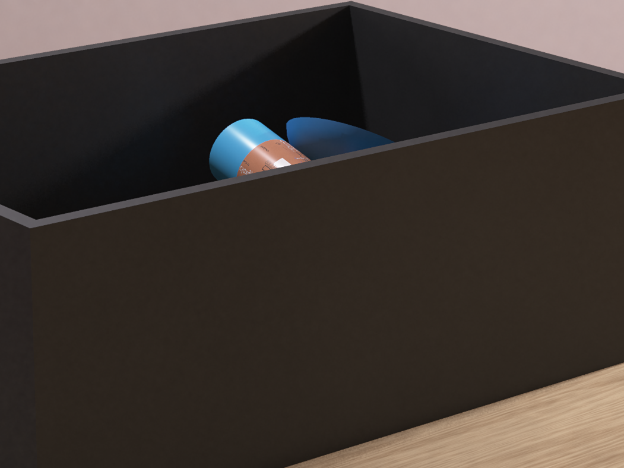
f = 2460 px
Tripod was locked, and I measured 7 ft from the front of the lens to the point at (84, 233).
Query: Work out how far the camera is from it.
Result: That's 7 ft.
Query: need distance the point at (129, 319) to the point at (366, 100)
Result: I get 3 ft.
